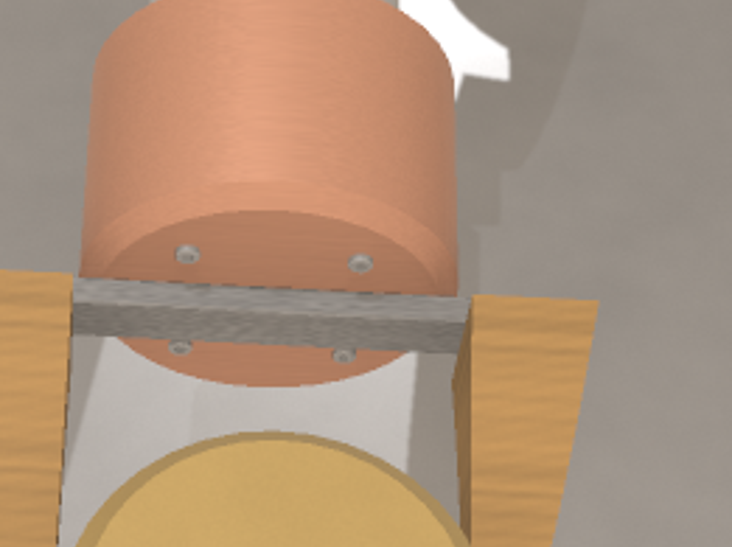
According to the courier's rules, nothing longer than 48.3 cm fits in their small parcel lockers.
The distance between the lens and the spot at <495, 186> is 75.3 cm.
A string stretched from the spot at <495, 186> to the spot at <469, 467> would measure 22 cm.
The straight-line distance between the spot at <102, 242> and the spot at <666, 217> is 23.4 cm.
